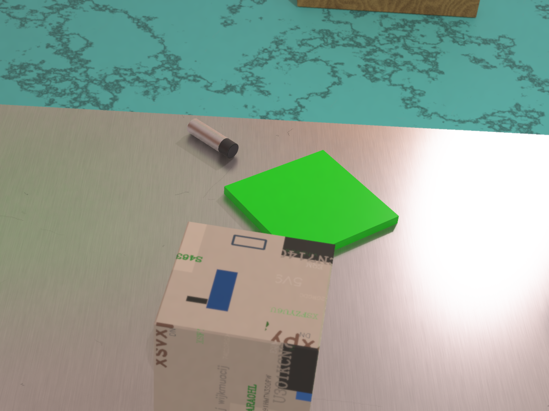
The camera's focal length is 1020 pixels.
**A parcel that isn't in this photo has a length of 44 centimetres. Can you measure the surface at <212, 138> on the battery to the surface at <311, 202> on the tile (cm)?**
11.2 centimetres

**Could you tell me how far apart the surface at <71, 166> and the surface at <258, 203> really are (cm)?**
16.3 centimetres

